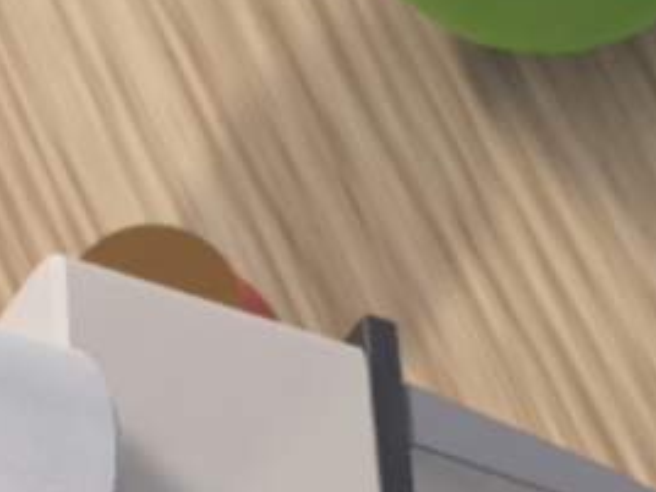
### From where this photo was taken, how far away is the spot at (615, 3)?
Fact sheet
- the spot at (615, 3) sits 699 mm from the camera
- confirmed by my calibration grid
699 mm.

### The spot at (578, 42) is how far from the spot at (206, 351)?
Approximately 175 mm.

